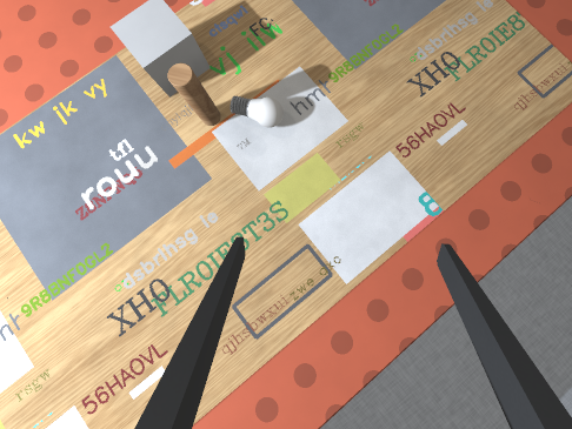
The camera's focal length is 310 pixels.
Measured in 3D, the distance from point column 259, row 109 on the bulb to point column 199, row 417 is 26.8 cm.
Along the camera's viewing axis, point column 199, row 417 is 27.5 cm out.
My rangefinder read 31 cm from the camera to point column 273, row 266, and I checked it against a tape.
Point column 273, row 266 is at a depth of 31 cm.
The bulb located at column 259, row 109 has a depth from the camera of 30 cm.
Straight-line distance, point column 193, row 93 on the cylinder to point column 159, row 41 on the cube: 7.1 cm.
